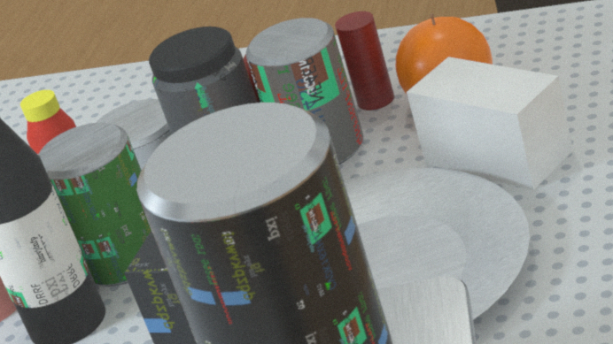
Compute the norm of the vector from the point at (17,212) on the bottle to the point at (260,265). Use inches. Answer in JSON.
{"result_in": 19.8}
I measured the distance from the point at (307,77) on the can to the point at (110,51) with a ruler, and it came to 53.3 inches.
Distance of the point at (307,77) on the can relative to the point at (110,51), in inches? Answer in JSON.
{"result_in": 53.3}
